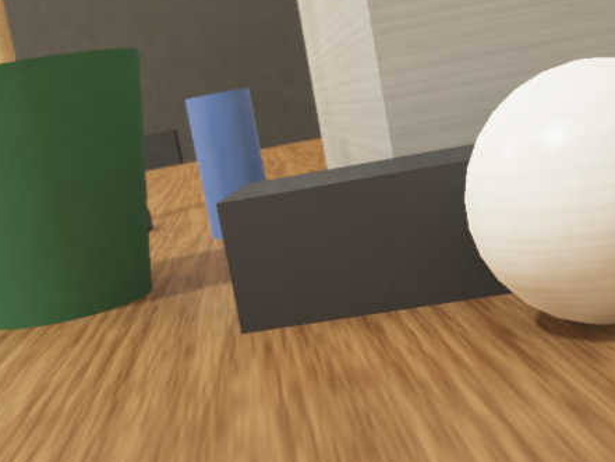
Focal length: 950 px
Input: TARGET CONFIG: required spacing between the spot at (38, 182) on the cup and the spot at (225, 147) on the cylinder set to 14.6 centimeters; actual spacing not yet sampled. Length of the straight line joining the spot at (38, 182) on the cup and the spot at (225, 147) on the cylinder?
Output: It comes to 15.7 centimeters.
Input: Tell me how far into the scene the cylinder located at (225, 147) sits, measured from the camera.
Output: Roughly 46.1 centimeters from the viewpoint.
